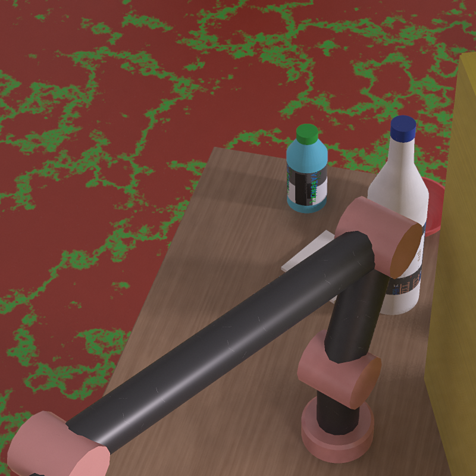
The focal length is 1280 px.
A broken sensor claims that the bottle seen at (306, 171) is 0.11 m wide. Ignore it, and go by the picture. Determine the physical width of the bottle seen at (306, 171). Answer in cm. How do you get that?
Distance from the camera ~ 178.4 cm
Endpoints: (287, 168), (326, 168)
Span in the image = 326 - 287 = 39 px
Physical span = distance from the camera * span in the image / focal length = 178.4 * 39 / 1280 = 5.4 cm
